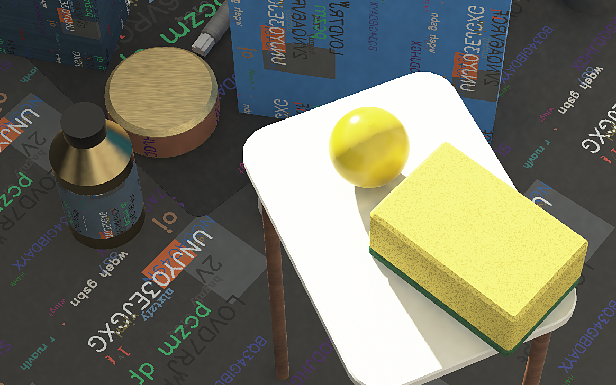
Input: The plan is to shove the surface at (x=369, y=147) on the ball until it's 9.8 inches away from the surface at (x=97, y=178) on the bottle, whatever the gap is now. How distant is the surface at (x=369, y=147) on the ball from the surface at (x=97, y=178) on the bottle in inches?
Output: about 12.3 inches
